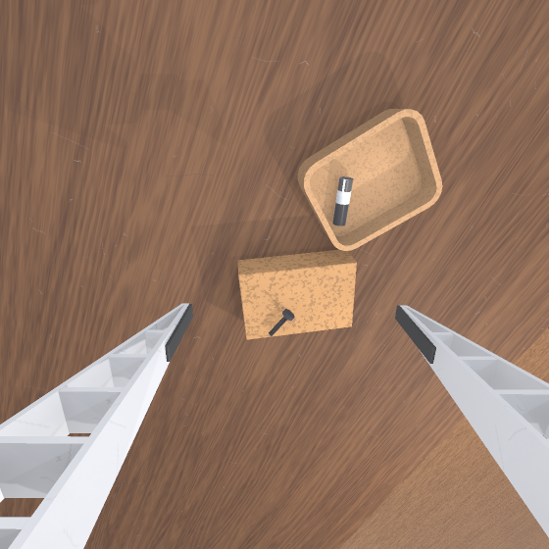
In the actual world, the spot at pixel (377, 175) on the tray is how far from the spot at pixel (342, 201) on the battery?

around 49 mm

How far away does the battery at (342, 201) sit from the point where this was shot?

around 335 mm

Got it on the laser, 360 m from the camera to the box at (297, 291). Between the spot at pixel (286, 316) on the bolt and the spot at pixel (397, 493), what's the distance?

around 2390 mm

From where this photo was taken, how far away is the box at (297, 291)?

It looks closer to 356 mm, so I'd double-check that 360 m.

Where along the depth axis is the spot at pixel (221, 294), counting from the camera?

around 389 mm

